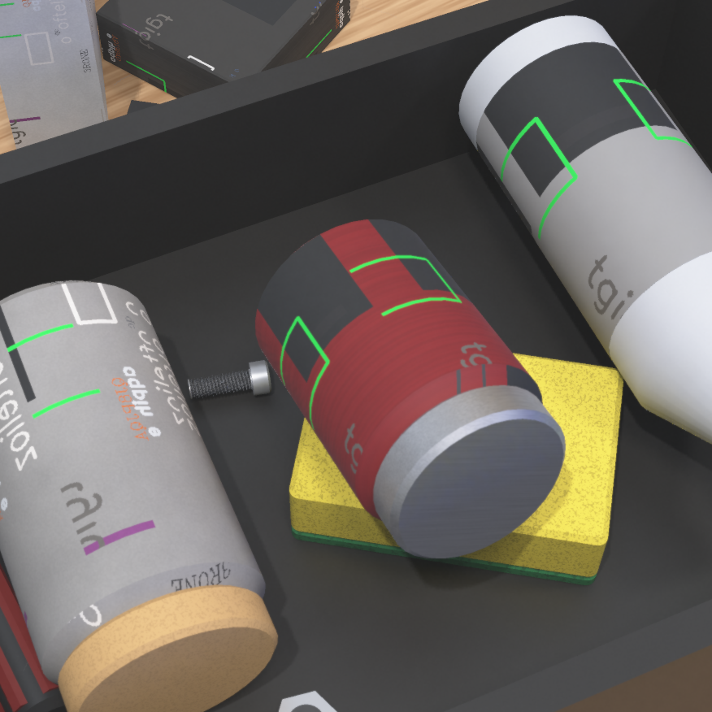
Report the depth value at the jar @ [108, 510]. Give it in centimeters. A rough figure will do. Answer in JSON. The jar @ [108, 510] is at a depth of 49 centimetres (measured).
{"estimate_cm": 49}
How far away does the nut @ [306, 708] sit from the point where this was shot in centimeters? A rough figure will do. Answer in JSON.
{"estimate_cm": 53}
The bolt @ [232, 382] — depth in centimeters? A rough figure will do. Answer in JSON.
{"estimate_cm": 59}
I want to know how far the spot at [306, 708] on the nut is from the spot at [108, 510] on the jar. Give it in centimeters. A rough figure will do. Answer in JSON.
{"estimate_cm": 10}
